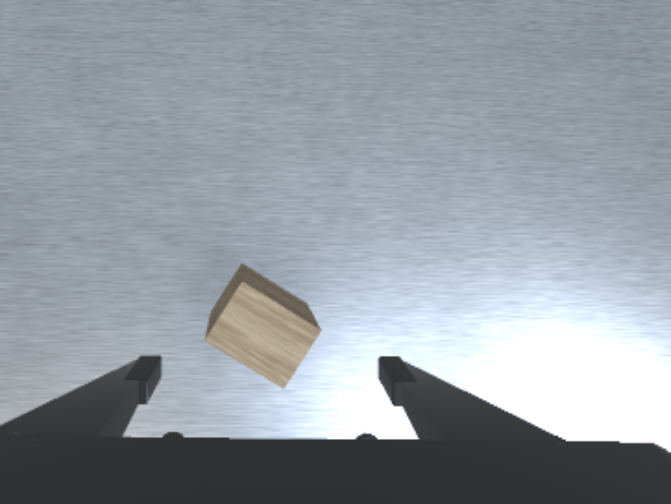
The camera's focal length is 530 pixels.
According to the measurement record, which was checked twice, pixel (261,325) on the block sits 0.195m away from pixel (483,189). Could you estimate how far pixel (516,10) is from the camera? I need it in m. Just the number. 0.387
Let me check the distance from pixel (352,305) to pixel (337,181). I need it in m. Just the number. 0.091
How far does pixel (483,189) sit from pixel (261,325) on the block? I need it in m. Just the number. 0.195
